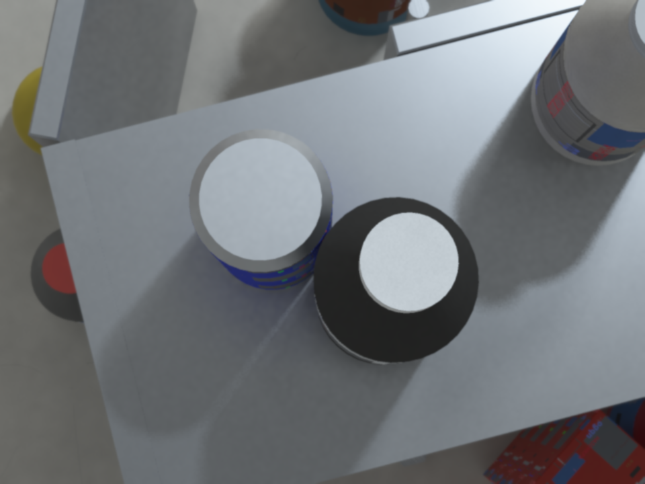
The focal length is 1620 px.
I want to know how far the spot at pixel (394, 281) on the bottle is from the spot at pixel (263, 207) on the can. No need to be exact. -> Around 11 centimeters, point to point.
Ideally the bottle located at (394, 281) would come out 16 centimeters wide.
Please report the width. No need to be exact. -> 6 centimeters, roughly.
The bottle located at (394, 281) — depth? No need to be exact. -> It's about 49 centimeters away.
